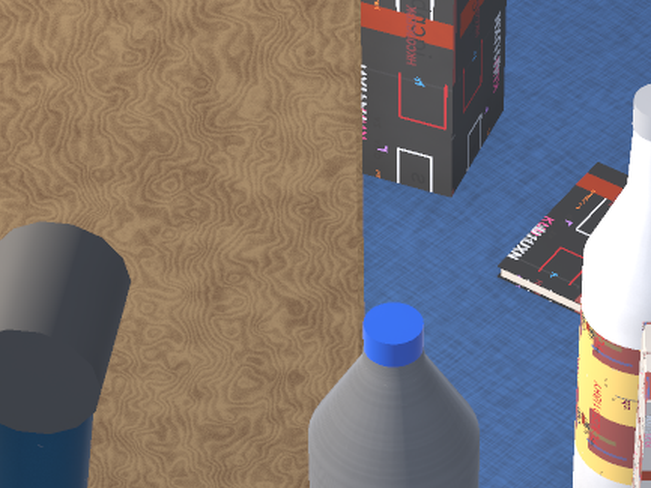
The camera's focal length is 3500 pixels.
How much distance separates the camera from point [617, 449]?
2.01 m.

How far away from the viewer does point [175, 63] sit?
1.73 m.

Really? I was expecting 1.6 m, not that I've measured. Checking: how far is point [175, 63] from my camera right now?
1.73 m.

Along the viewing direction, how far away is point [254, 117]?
1.75 m.

